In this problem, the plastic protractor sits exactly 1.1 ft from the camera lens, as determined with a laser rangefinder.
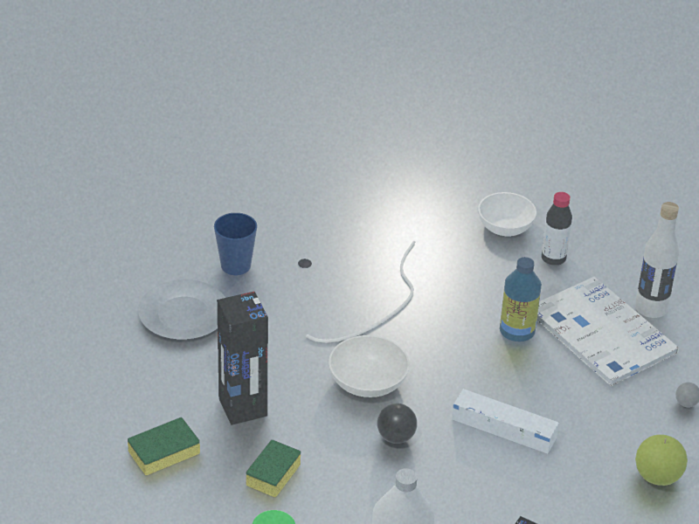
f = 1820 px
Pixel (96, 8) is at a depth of 13.2 ft.
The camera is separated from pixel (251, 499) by 9.6 ft.
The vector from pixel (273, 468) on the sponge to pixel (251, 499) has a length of 0.2 ft.
